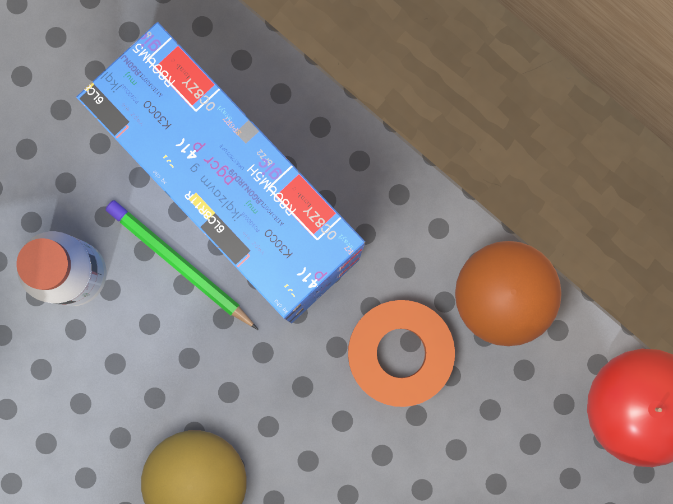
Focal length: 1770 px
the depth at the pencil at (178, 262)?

That's 45.3 inches.

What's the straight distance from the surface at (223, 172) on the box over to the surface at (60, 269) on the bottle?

That's roughly 5.3 inches.

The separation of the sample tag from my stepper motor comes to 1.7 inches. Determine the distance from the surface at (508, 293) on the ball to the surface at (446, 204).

3.8 inches or so.

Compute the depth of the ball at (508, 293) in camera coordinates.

Roughly 43 inches from the viewpoint.

